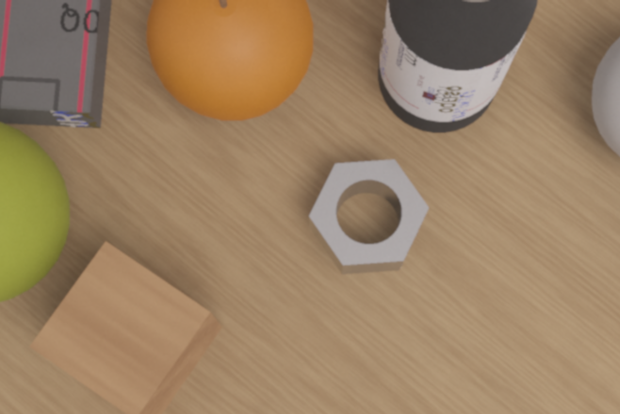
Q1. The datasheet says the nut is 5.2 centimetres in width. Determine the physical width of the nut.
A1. In reality, the nut is 5.2 centimetres wide.

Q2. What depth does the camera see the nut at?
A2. Relative to the camera, the nut sits at a depth of 53.8 centimetres.

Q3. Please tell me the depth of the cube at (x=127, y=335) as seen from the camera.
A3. The depth of the cube at (x=127, y=335) is 48.7 centimetres.

